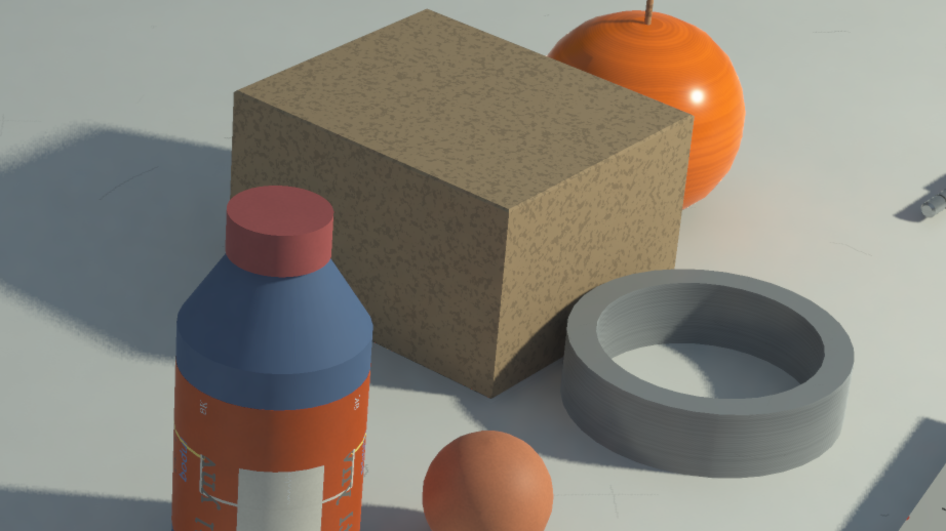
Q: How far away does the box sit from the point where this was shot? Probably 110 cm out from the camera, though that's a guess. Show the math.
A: True span ≈ 14.8 cm
Endpoints: (233, 113), (633, 273)
Span in the image = √((633 − 233)² + (273 − 113)²) = 431 px
Focal length ≈ 2870 px
Depth = focal length × true span / span in the image = 2870 × 14.8 / 431 = 98.6 cm
